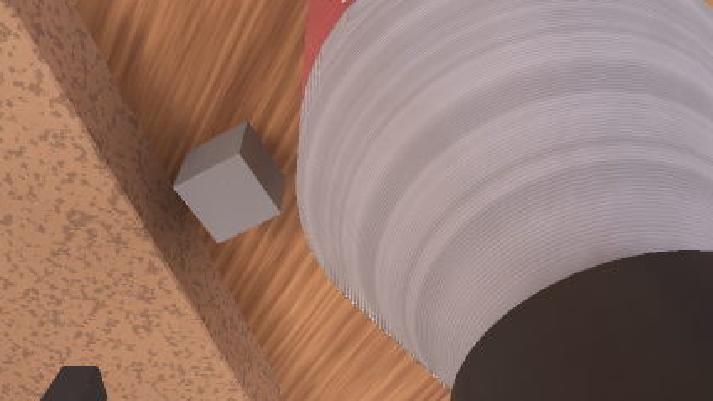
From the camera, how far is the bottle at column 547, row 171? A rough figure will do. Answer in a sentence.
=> Its depth is about 5 centimetres.
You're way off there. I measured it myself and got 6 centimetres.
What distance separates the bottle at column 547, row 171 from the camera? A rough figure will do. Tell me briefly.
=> Depth: 6 centimetres.
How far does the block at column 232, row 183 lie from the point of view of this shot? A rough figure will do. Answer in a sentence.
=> The depth is 21 centimetres.
